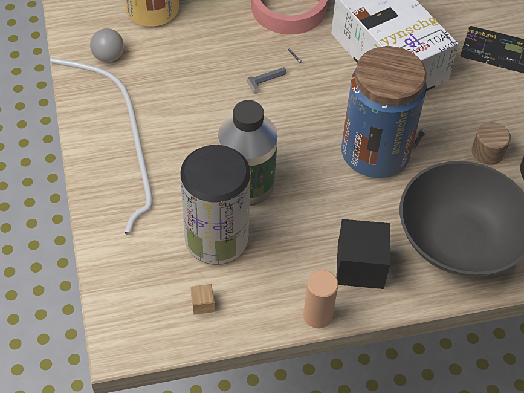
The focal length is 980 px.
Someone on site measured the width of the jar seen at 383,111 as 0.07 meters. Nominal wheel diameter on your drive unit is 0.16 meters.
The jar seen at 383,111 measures 0.07 meters across.
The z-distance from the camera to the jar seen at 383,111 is 0.94 meters.
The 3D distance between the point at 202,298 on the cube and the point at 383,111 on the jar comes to 0.25 meters.
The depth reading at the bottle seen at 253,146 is 0.94 meters.
